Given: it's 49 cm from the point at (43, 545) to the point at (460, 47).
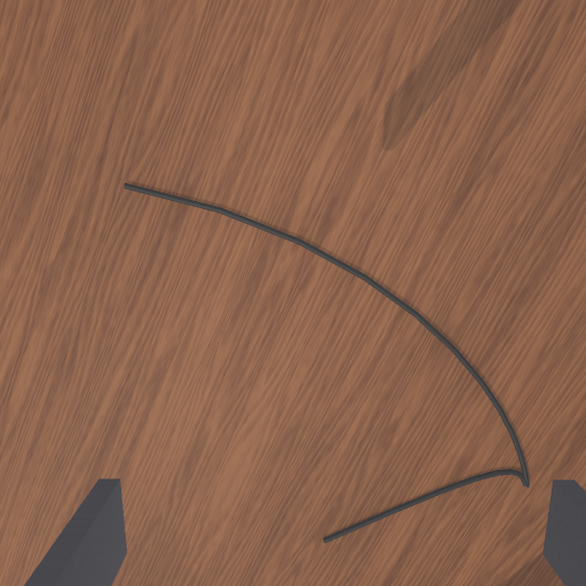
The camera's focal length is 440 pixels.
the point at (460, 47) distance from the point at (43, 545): 49 cm
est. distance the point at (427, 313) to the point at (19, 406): 32 cm
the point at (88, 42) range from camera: 29 cm
